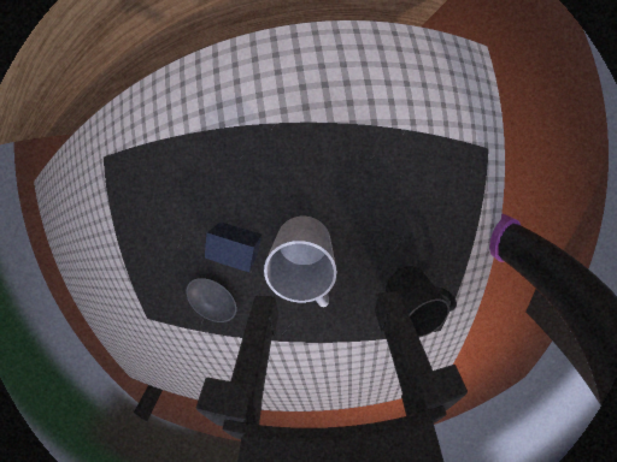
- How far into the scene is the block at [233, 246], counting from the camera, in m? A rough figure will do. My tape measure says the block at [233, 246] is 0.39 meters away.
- 0.39 meters.
